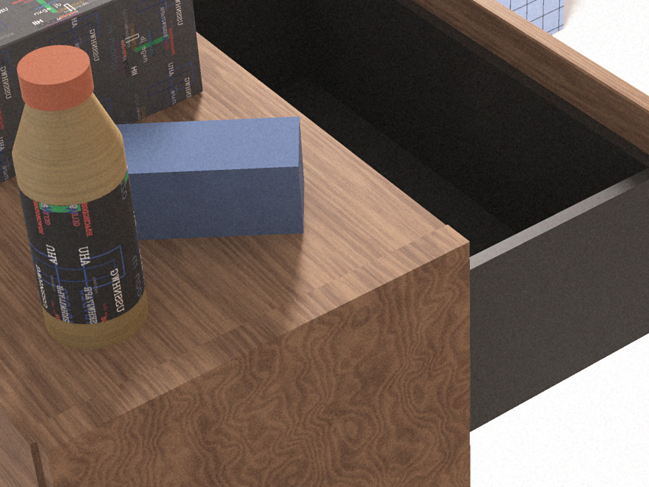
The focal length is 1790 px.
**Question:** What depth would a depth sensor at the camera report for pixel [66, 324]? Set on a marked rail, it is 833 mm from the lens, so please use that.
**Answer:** 833 mm

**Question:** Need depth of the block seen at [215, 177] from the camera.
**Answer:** 879 mm

